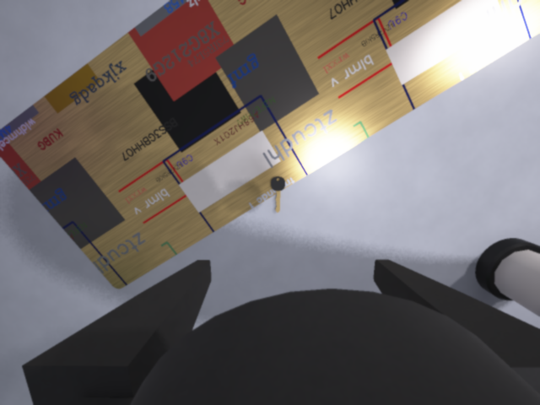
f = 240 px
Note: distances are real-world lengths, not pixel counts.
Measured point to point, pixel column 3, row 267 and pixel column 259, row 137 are 41.2 cm apart.
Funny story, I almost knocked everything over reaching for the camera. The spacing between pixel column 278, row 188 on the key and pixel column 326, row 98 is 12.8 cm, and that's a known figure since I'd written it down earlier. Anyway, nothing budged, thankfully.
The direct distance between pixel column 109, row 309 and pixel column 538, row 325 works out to 66.7 cm.
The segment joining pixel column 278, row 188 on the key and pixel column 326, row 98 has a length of 12.8 cm.
